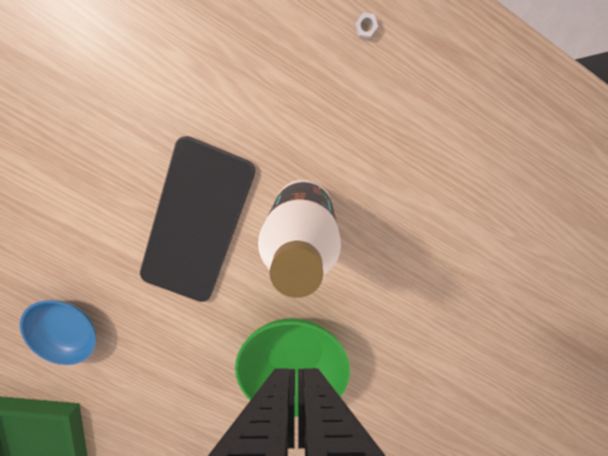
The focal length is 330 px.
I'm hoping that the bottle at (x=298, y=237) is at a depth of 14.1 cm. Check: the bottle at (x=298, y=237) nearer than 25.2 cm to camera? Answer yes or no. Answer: yes
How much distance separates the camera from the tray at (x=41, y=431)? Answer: 42 cm.
